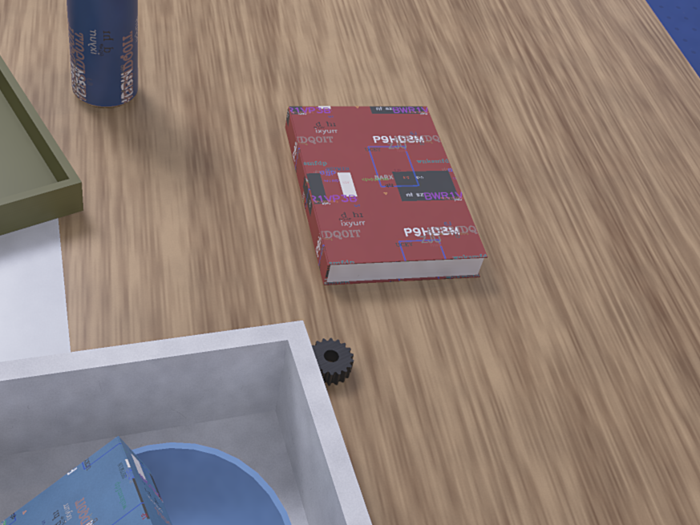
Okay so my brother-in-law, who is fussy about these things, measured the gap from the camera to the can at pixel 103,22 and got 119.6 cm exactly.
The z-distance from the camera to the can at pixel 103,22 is 119.6 cm.
